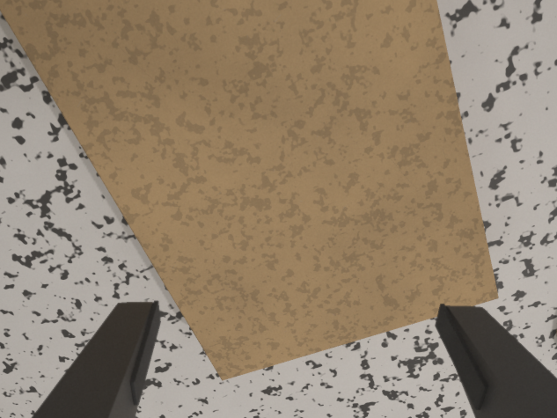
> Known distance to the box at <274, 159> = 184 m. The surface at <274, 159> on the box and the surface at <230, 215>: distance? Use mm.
30 millimeters
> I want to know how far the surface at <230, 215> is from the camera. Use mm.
194 millimeters
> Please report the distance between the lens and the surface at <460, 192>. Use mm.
195 millimeters
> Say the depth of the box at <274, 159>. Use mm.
Roughly 184 millimeters. The 184 m figure must have the wrong number or unit.
